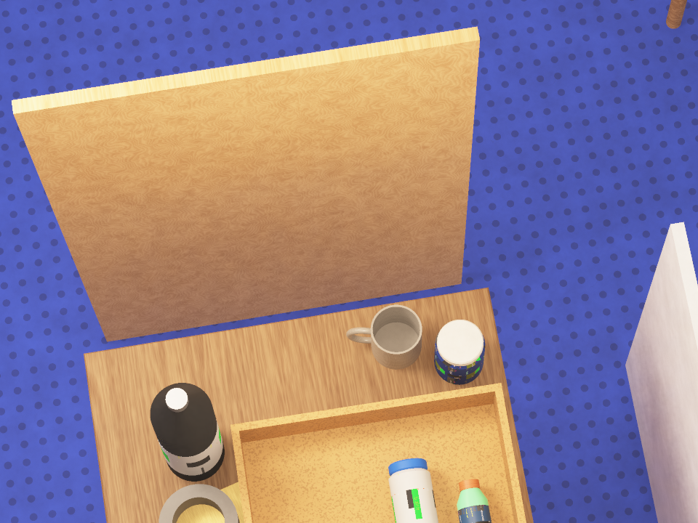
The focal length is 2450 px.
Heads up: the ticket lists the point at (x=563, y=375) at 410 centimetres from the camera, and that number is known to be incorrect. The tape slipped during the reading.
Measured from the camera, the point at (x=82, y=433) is 430 centimetres away.
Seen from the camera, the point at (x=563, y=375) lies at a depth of 431 centimetres.
